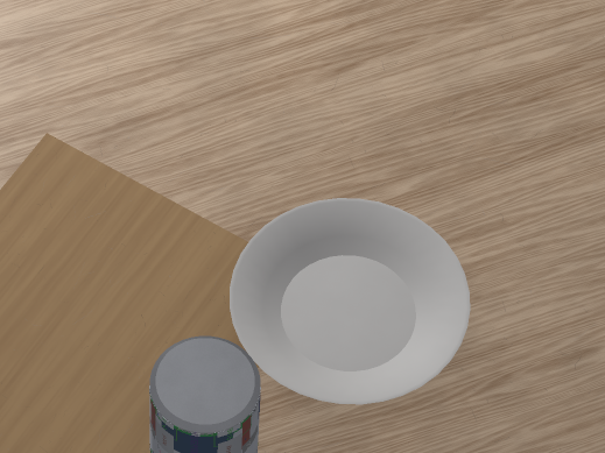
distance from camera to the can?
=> Close to 1.95 m.
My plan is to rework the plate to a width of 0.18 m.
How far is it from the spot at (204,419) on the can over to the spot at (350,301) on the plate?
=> Around 0.22 m.
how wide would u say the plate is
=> Looks like 0.17 m.
